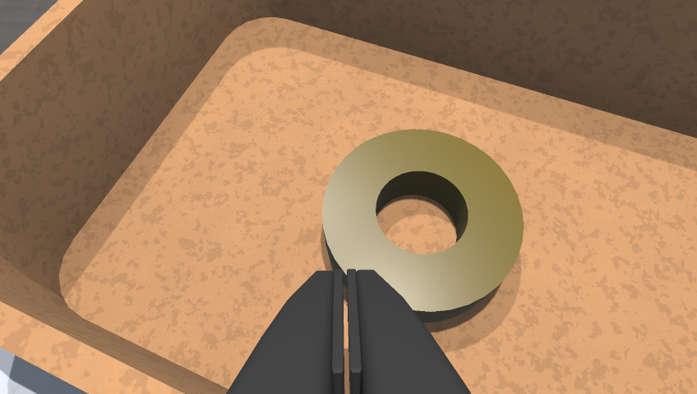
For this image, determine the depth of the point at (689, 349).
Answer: 144 mm.
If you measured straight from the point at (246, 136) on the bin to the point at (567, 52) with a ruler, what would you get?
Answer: 138 mm.
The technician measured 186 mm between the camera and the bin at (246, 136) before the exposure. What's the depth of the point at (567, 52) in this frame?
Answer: 173 mm.
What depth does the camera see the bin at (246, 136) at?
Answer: 186 mm.
